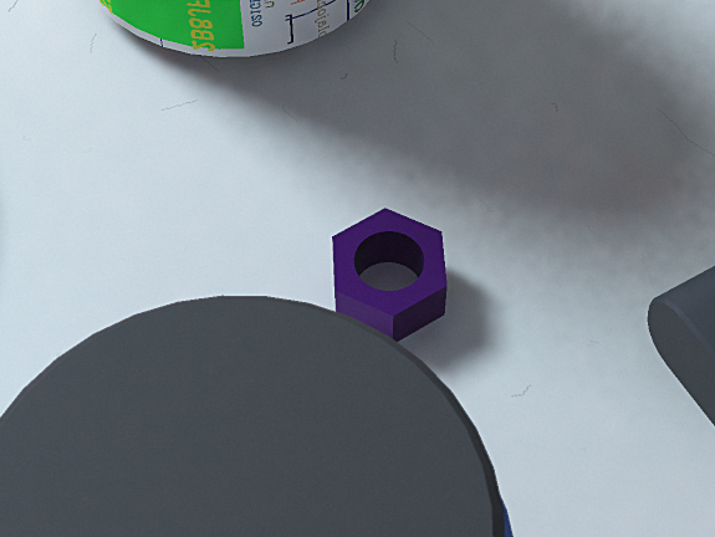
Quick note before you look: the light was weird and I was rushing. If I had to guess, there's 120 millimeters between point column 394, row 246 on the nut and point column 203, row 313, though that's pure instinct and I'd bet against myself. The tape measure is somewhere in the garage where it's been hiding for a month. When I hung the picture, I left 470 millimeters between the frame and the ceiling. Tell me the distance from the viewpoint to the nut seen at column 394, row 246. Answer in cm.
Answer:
36.7 centimetres.
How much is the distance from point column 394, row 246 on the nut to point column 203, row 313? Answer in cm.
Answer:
12.7 centimetres.
